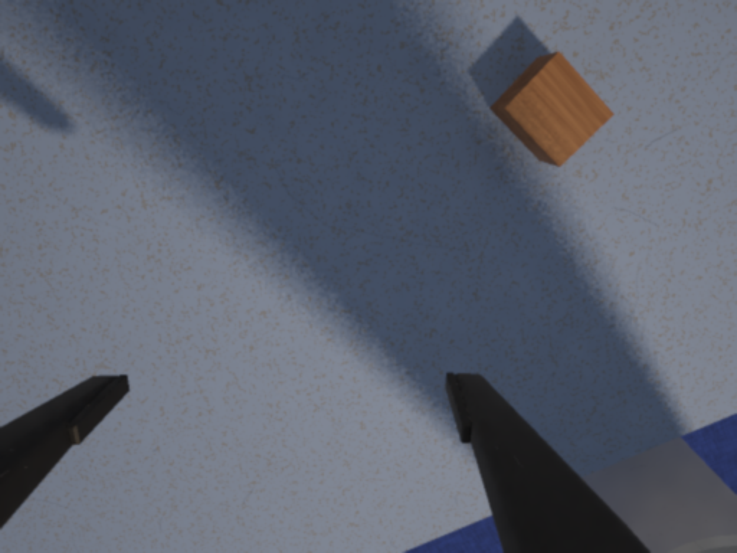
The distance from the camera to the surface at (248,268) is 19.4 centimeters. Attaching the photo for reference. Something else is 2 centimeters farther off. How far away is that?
21.4 centimeters
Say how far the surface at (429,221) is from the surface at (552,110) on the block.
Approx. 5.7 centimeters
